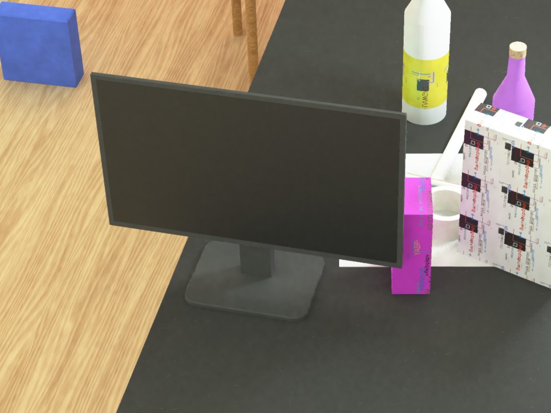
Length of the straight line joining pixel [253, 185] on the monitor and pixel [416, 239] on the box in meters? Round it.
0.3 m
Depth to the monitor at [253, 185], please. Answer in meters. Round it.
2.6 m
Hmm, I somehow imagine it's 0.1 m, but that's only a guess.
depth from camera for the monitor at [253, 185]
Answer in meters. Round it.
2.6 m
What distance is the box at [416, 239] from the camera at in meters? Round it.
2.7 m
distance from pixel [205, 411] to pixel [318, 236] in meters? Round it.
0.4 m
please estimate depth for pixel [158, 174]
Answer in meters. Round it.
2.7 m
